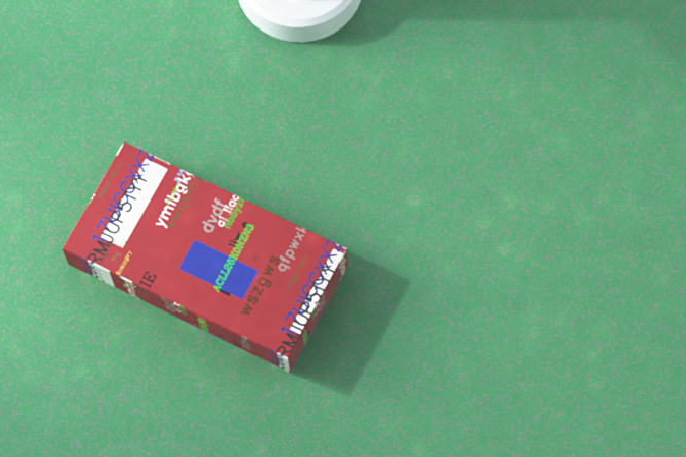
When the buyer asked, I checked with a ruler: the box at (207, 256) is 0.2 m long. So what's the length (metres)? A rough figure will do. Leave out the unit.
0.2
